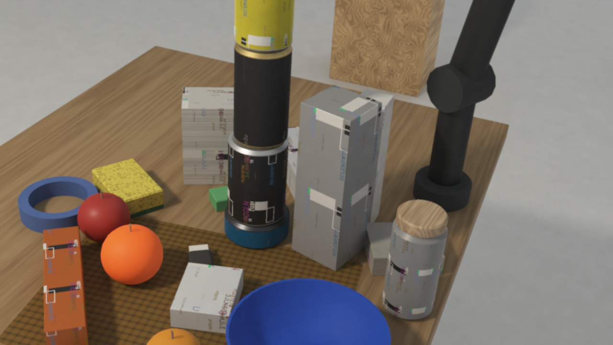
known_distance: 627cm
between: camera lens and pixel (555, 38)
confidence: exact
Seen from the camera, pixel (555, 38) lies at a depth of 627cm.
